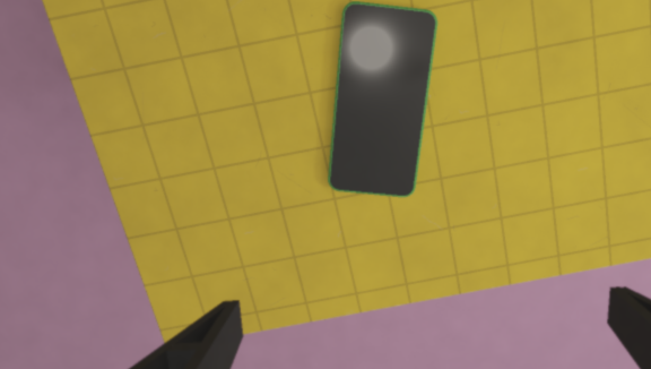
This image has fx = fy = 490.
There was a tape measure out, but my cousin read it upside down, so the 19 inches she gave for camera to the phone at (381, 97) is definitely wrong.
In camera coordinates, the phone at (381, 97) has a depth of 15 inches.
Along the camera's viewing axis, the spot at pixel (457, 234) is 16 inches out.
